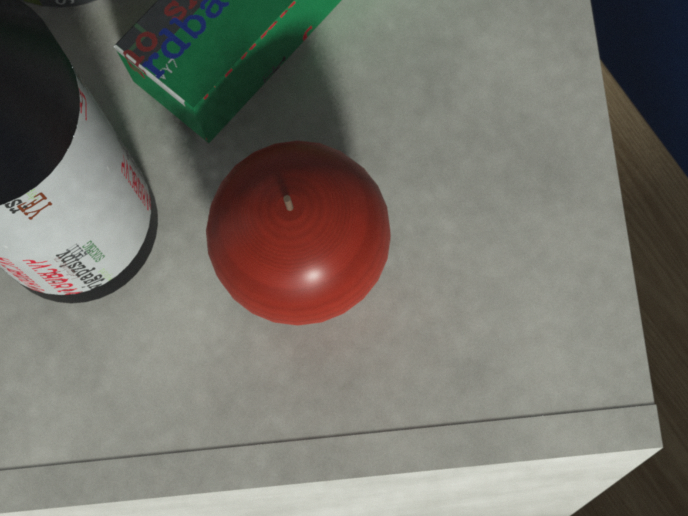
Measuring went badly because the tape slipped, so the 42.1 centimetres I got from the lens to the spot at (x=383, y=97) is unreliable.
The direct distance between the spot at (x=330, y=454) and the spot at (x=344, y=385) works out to 2.7 centimetres.
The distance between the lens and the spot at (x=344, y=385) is 51 centimetres.
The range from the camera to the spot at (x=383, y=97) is 54.1 centimetres.
